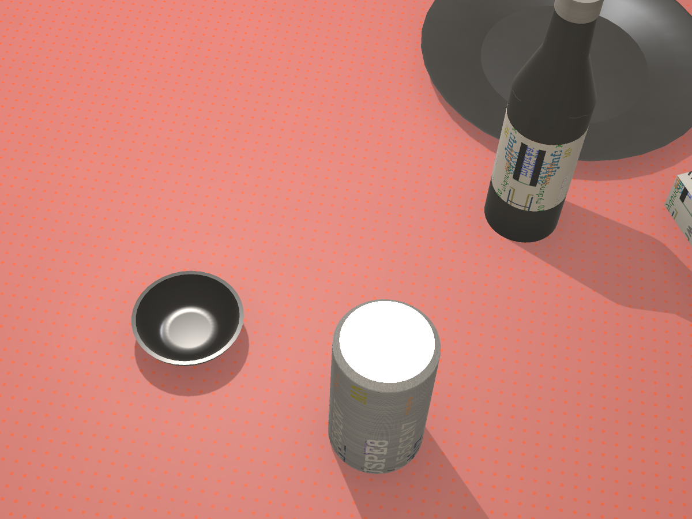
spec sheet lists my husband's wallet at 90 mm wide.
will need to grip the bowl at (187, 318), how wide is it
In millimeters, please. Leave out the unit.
79

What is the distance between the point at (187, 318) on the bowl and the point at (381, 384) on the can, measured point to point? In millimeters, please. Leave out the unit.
213

